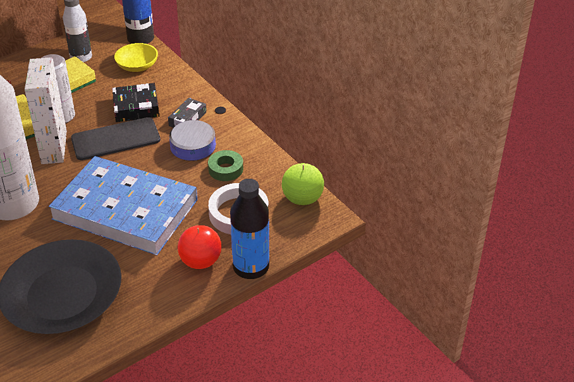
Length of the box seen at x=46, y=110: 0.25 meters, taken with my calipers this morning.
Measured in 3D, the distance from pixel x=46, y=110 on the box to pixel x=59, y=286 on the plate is 0.42 meters.
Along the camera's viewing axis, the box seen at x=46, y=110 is 1.93 meters out.
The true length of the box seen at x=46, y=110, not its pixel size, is 0.25 meters.
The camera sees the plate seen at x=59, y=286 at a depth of 1.72 meters.
